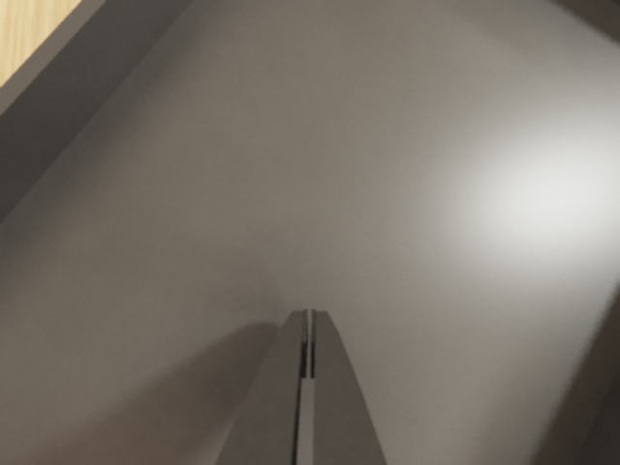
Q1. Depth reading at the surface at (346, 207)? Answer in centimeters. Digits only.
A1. 13.3

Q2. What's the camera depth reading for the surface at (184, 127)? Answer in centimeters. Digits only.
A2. 13.3

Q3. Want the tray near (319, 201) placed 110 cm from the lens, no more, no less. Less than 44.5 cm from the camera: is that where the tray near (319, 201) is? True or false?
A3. true

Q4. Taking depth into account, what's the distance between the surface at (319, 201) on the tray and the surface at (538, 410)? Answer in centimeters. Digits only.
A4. 10.1

